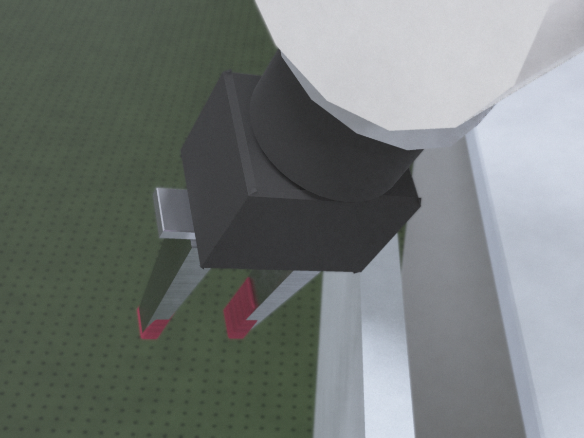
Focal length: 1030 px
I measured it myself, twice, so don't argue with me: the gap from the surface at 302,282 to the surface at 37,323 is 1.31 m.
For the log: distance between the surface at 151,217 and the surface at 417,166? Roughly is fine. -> It comes to 0.91 m.
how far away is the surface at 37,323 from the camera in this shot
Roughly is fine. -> 1.64 m.
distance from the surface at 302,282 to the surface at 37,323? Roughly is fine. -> According to the information above, 1.31 m.
